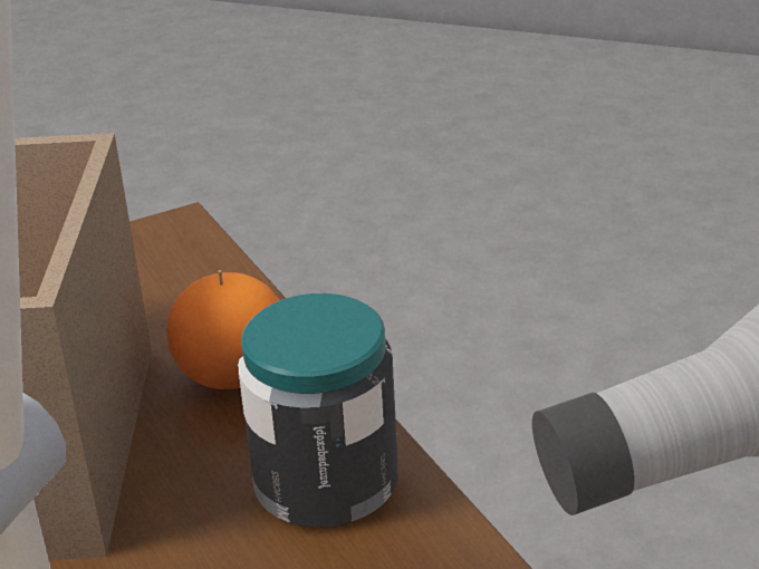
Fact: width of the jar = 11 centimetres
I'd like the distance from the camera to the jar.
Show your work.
Real size = 11.0 cm (as stated)
Edge pixels: (244, 413), (394, 406)
Apparent size = sqrt((394 - 244)**2 + (413 - 406)**2) = 150 px
Focal length ~ 1240 px
Depth = focal length * real size / apparent size = 1240 * 11.0 / 150 = 90.9 cm
